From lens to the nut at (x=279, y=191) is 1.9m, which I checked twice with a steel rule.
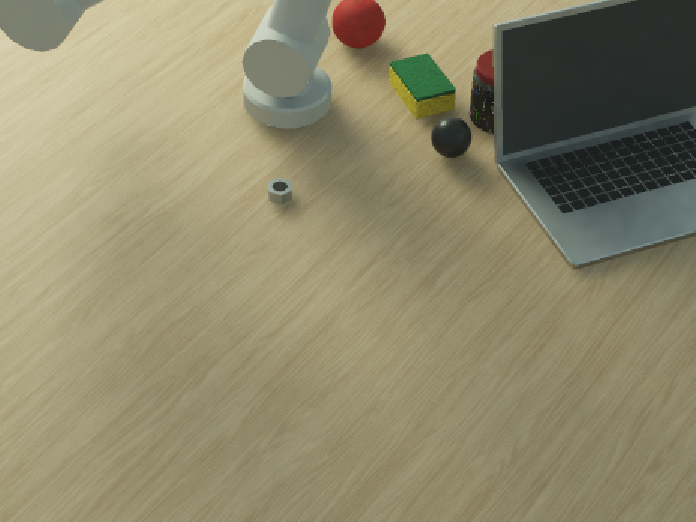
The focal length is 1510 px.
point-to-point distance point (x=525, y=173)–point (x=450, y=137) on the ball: 0.1m.
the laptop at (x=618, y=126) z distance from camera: 2m.
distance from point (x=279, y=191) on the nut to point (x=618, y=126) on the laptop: 0.5m.
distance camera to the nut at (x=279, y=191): 1.9m.
